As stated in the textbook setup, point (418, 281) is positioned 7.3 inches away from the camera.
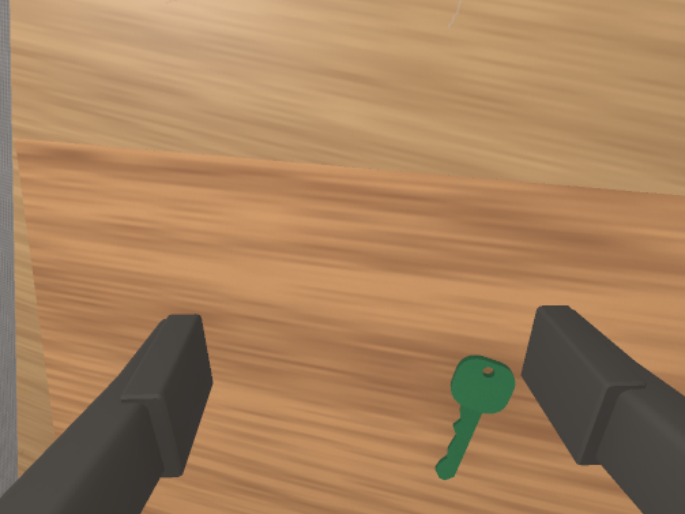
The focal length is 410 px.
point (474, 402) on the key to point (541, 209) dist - 3.6 inches.
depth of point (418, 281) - 7.3 inches.
